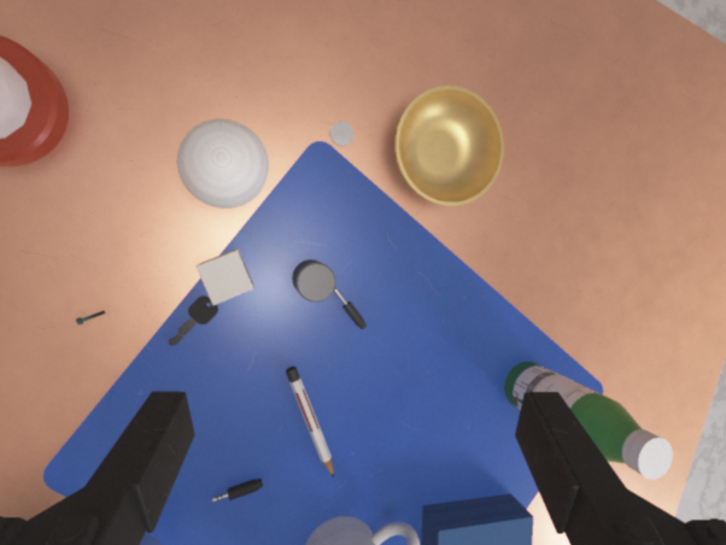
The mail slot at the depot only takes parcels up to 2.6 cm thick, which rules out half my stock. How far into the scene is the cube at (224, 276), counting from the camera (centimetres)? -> 32
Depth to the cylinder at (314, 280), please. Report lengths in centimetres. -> 33
